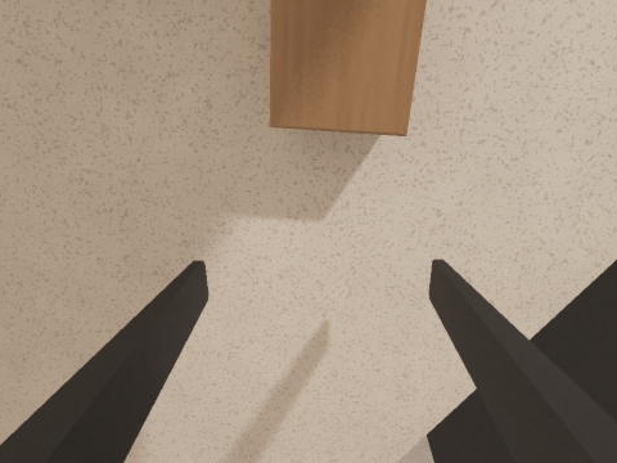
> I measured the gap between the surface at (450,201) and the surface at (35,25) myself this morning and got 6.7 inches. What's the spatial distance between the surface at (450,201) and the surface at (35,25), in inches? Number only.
6.7
